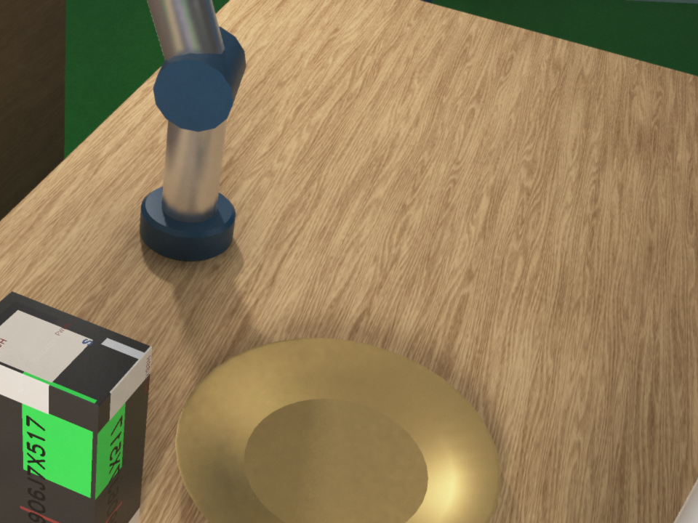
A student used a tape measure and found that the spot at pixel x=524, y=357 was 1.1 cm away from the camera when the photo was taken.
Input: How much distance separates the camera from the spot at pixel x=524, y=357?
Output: About 97.4 cm, going by the photo. Is 1.1 cm a typo?
